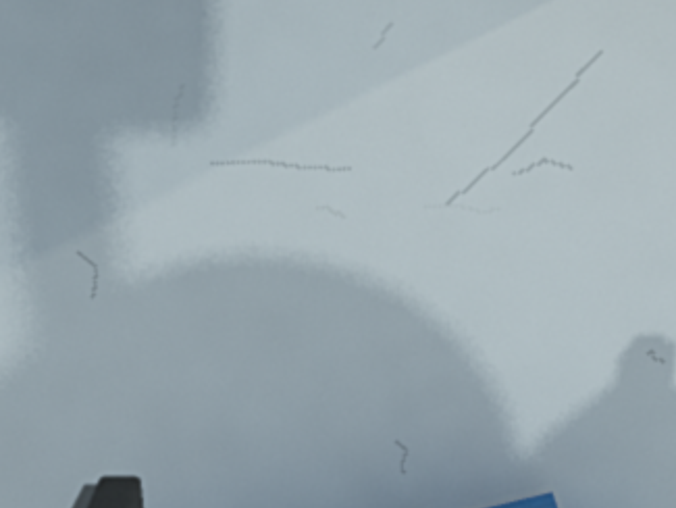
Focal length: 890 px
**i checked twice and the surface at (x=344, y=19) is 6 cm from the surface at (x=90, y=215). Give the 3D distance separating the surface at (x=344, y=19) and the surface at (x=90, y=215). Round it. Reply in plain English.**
The segment joining the surface at (x=344, y=19) and the surface at (x=90, y=215) has a length of 6 cm.

